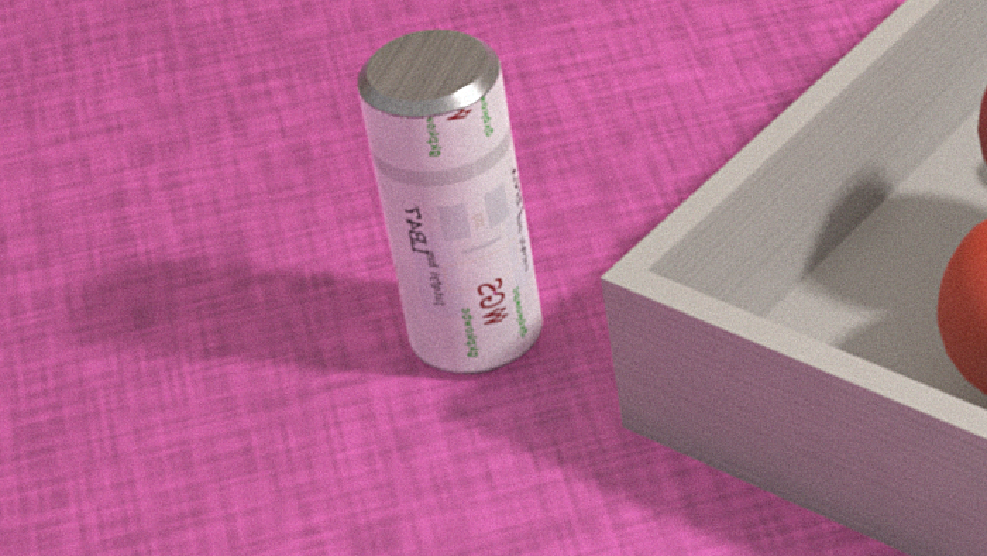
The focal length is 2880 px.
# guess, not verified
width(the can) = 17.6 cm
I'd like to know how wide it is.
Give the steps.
Distance ≈ 108.6 cm
Endpoints: (384, 213), (520, 190)
Size in the image = √((520 - 384)² + (213 - 190)²) = 138 px
Physical size = distance · size in the image / focal length = 108.6 · 138 / 2880 = 5.2 cm
